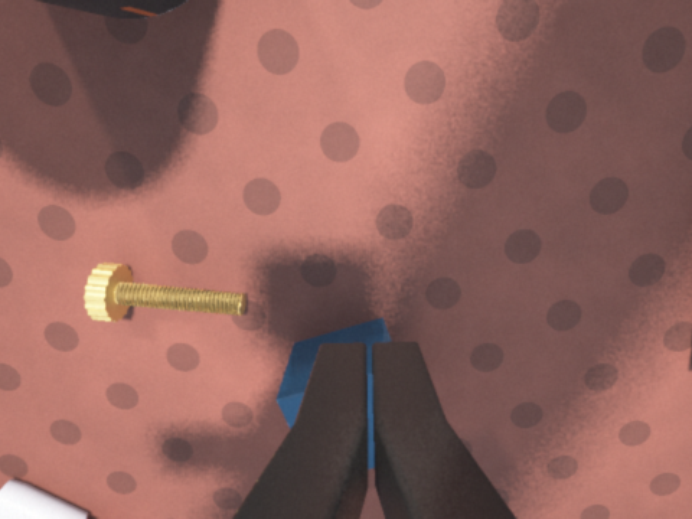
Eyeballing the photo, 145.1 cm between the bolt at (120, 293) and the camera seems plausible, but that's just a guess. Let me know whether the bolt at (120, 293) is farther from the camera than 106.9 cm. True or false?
False.

